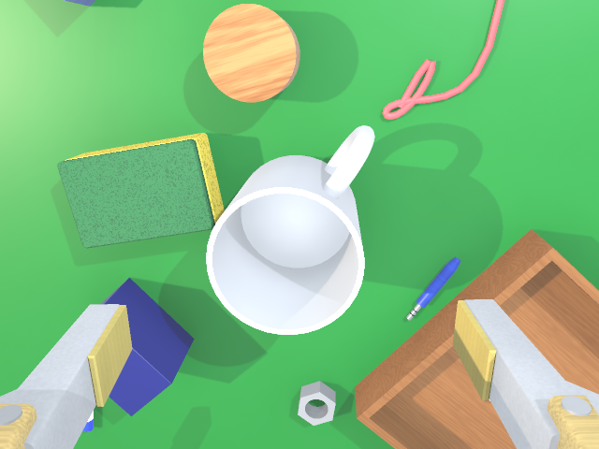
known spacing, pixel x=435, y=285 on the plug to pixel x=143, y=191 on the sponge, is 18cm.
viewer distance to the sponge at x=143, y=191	27.6cm
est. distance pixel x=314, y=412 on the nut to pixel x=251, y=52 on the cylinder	23.4cm
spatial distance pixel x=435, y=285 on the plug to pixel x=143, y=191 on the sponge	18cm
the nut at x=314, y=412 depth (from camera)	34.3cm
